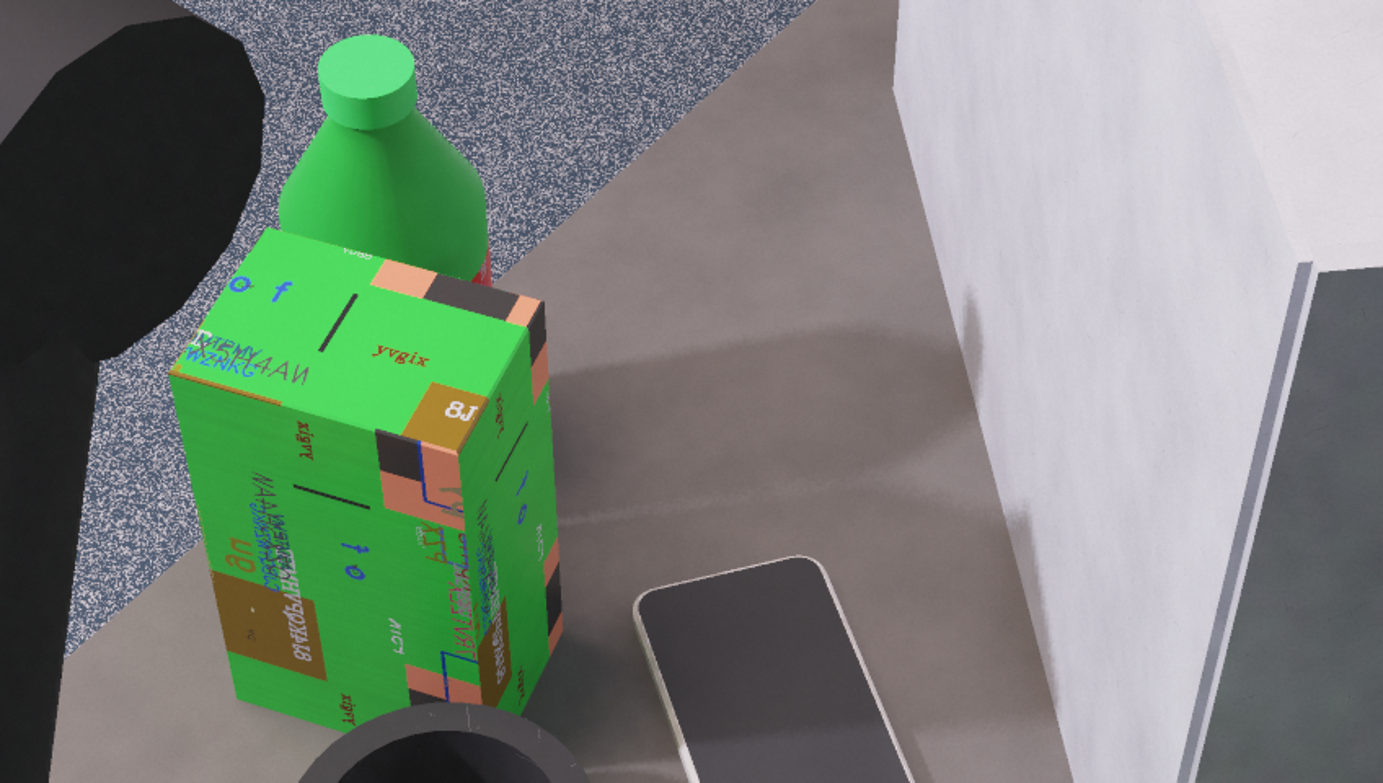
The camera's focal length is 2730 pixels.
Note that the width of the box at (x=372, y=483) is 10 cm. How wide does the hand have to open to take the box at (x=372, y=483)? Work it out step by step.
True size ≈ 10.0 cm (as stated)
So the width is 10.0 cm.
